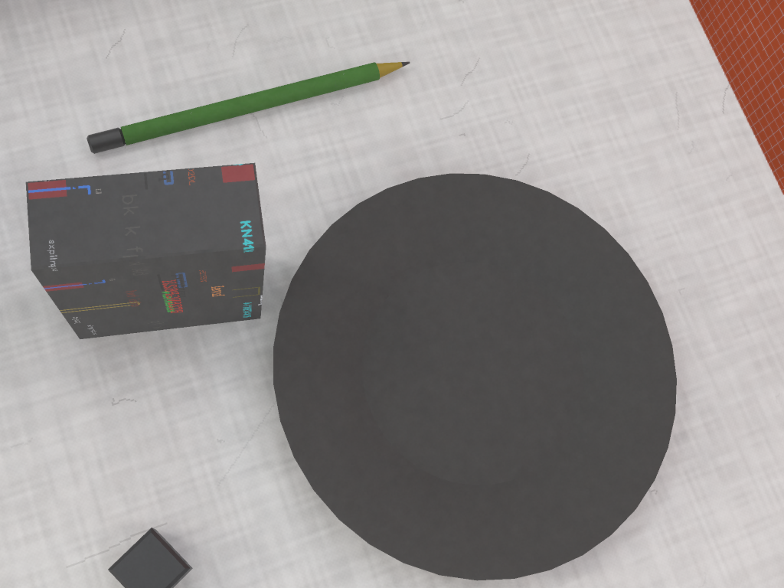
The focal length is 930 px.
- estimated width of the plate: 16.9 cm.
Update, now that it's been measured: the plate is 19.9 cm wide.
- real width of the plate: 19.9 cm.
